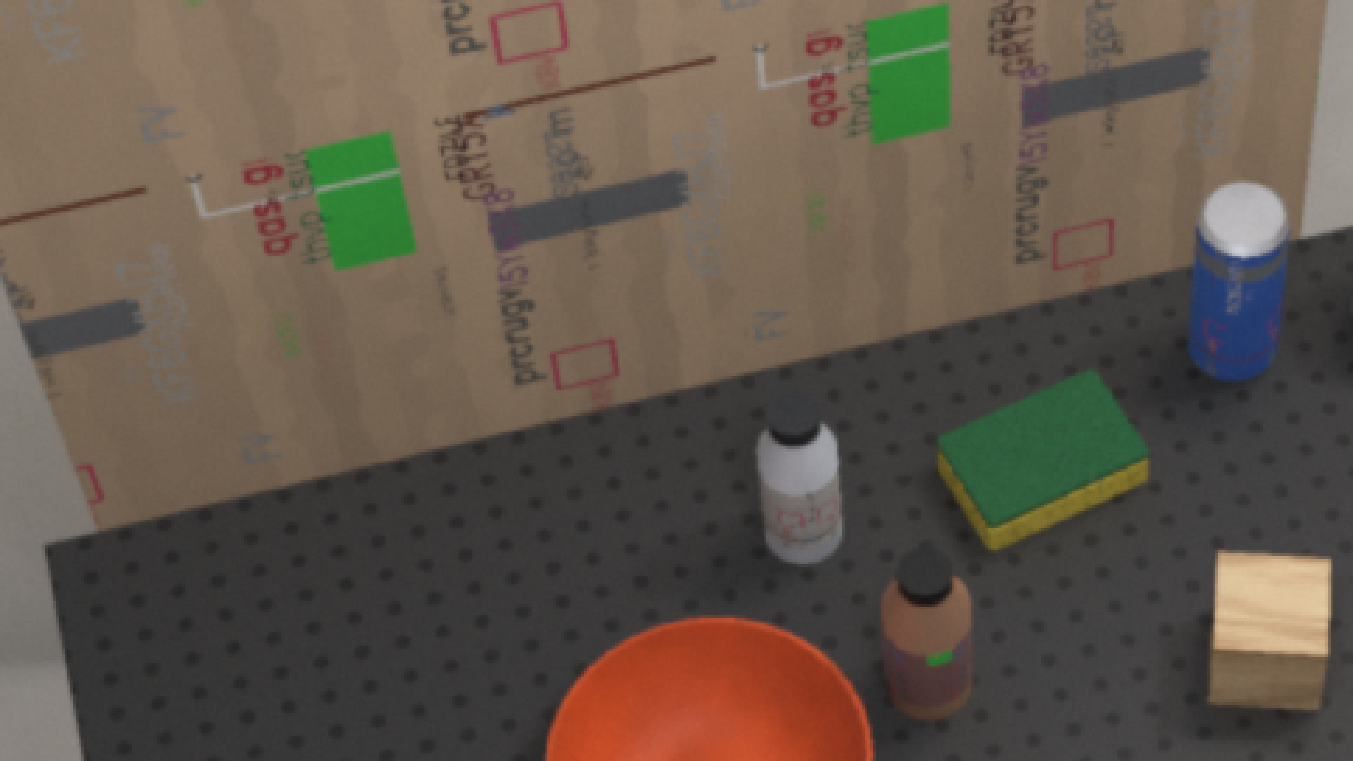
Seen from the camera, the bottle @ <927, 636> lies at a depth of 2.02 m.
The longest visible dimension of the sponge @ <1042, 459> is 0.11 m.
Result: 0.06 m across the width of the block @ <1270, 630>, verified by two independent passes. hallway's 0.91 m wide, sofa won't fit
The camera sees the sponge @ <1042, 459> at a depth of 2.1 m.
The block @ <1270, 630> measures 0.06 m across.
